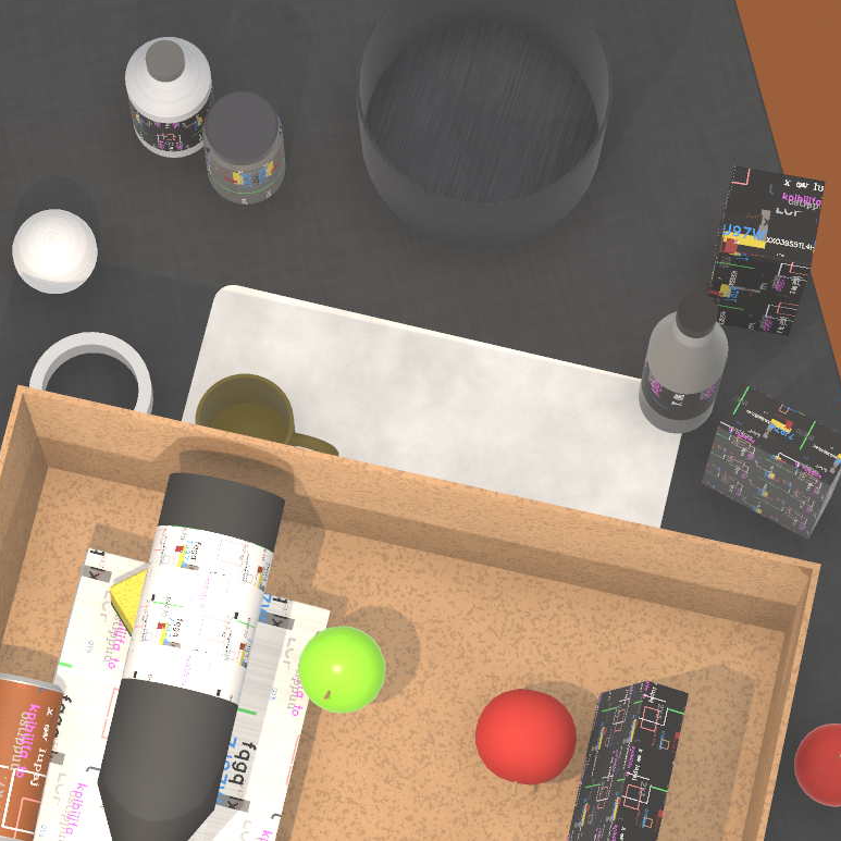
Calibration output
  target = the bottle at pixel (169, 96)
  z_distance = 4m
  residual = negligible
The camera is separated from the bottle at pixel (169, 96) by 4m.
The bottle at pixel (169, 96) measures 0.08m across.
